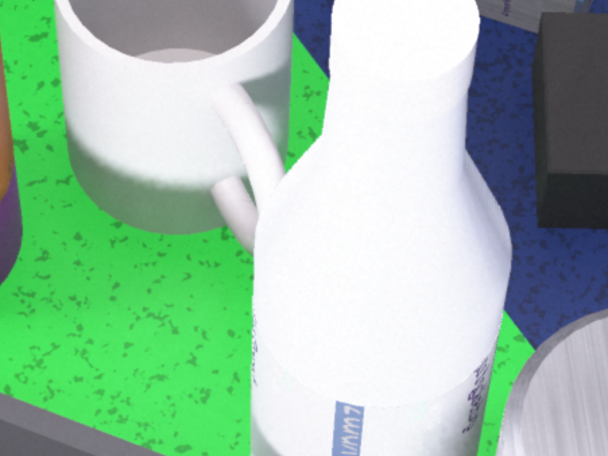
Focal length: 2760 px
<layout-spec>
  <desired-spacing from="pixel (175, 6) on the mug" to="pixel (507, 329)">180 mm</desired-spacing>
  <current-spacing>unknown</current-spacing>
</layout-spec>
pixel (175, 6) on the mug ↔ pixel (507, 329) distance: 137 mm
